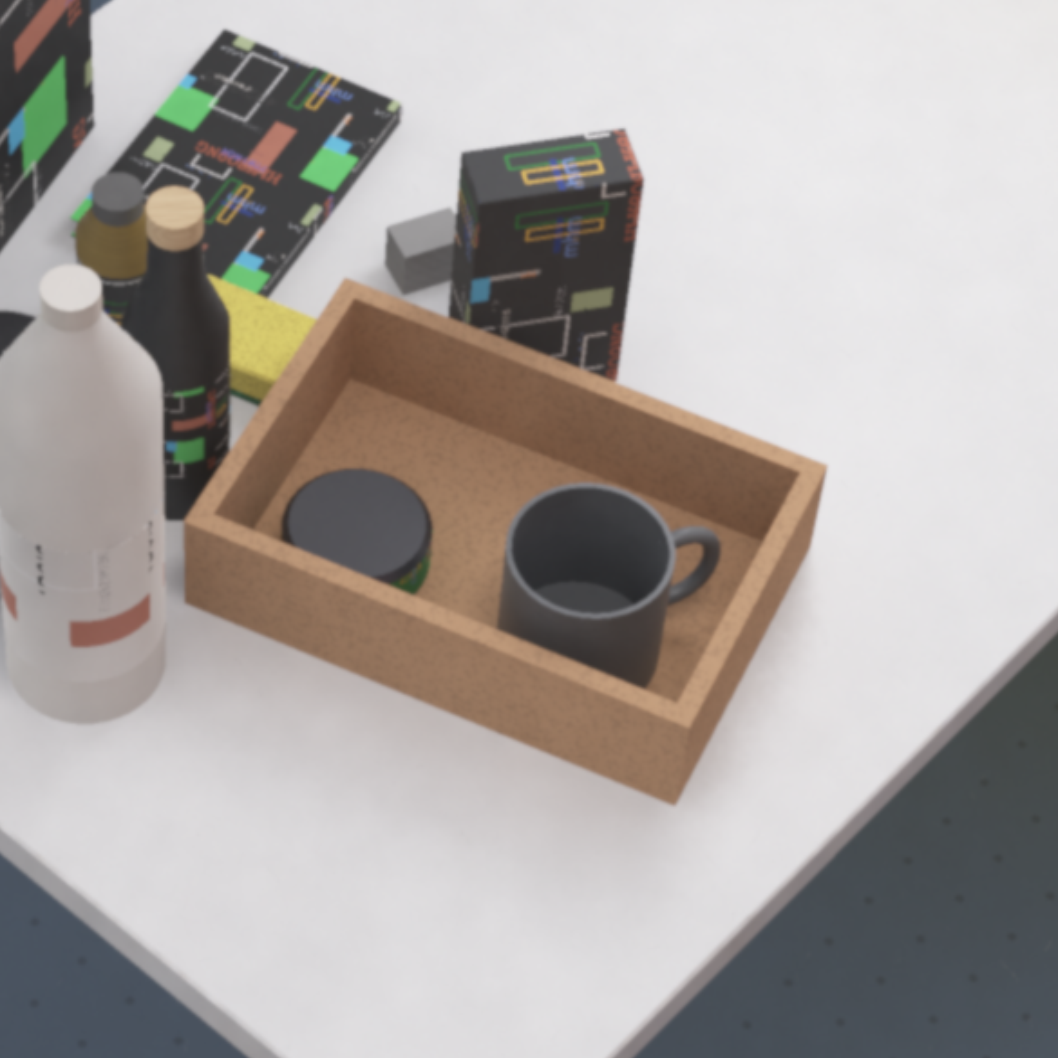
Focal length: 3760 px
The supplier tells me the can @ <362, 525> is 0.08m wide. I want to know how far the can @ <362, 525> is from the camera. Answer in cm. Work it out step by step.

Physical size: about 8.0 cm (as stated)
Edge pixels: (295, 492), (431, 547)
Size in pixels = sqrt((431 - 295)^2 + (547 - 492)^2) = 147 px
Depth = focal length * physical size / size in pixels = 3760 * 8.0 / 147 = 204.6 cm
